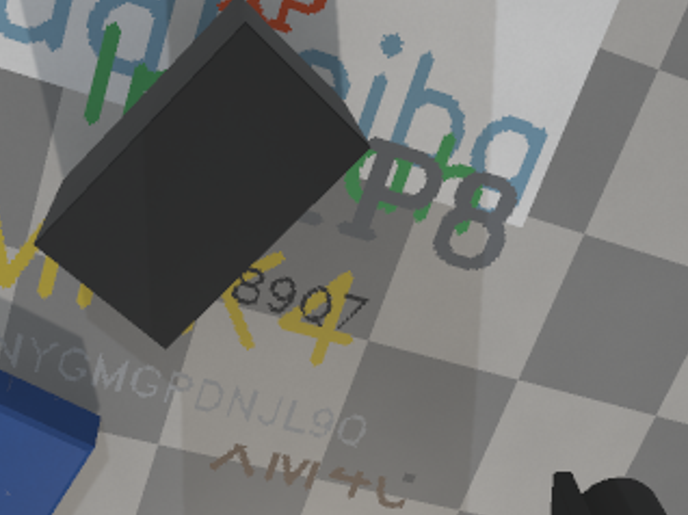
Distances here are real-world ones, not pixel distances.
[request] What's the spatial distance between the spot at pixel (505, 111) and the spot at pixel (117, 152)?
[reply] 9 cm
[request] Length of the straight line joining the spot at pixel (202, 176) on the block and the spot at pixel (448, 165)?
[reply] 7 cm
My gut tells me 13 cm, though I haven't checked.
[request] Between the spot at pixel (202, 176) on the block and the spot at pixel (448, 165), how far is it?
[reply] 7 cm
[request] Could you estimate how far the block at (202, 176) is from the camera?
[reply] 17 cm
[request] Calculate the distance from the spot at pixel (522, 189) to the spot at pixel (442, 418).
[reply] 6 cm
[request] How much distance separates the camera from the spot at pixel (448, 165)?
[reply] 22 cm
